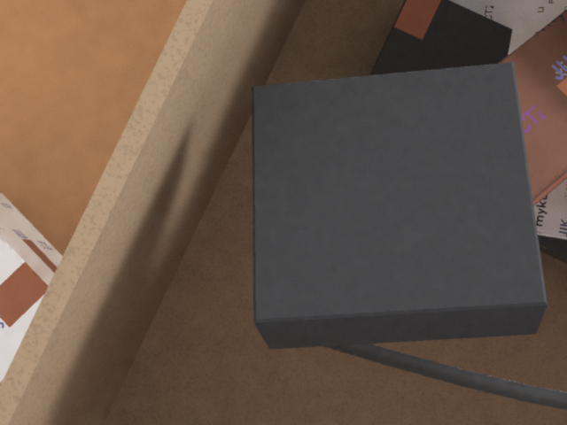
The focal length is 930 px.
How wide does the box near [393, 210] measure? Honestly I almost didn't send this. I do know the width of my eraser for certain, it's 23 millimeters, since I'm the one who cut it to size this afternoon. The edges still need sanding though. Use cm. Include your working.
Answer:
Distance from the camera ≈ 27.2 cm
Edges: (252, 214), (532, 197)
Size in pixels = √((532 − 252)² + (214 − 197)²) = 281 px
True size = distance from the camera × size in pixels / focal length = 27.2 × 281 / 930 = 8.2 cm
